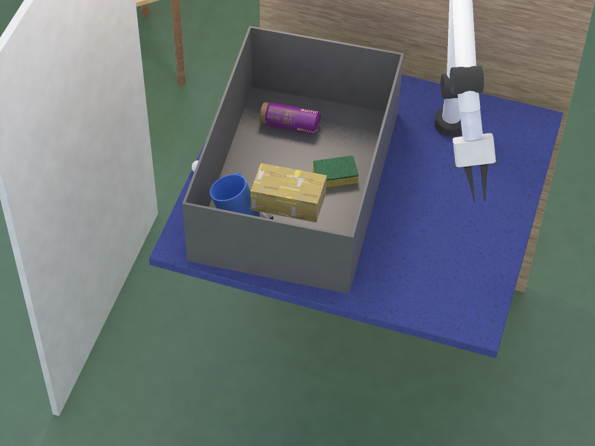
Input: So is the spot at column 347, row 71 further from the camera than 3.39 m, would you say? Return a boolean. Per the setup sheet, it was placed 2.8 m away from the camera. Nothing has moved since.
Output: False
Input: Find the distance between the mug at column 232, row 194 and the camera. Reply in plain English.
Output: The camera sees the mug at column 232, row 194 at a depth of 2.6 m.
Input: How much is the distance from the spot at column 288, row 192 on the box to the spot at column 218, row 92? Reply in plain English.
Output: As the crow flies, the spot at column 288, row 192 on the box to the spot at column 218, row 92 is 1.4 m.
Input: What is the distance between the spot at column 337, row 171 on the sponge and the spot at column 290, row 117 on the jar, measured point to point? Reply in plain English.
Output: The spot at column 337, row 171 on the sponge and the spot at column 290, row 117 on the jar are 0.16 m apart.
